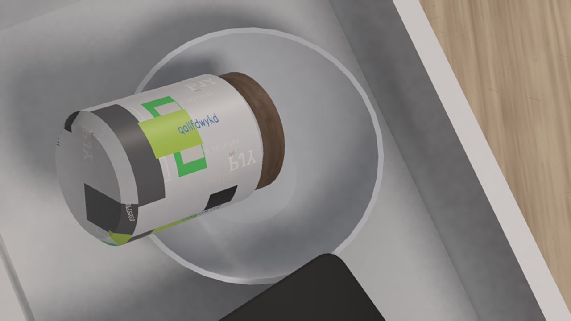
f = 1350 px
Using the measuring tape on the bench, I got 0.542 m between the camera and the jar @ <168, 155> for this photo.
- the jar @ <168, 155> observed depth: 0.542 m
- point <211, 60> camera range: 0.628 m
